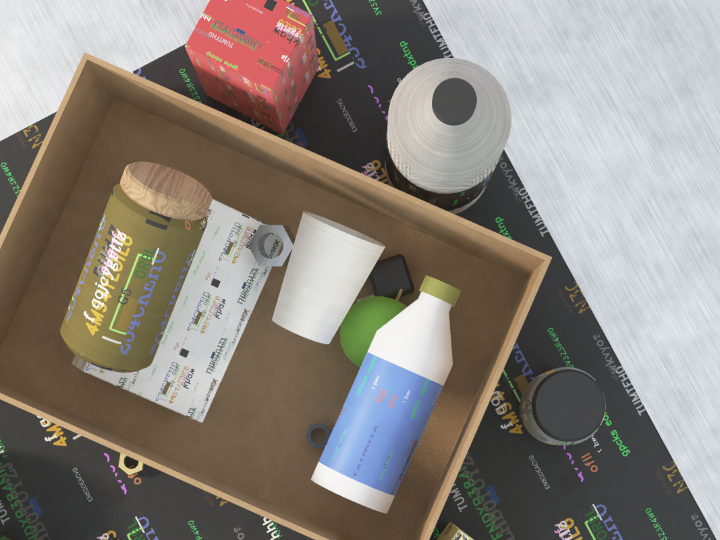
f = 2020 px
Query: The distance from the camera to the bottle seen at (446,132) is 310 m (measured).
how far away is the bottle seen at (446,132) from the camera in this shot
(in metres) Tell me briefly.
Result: It looks closer to 1.39 m, so I'd double-check that 310 m.
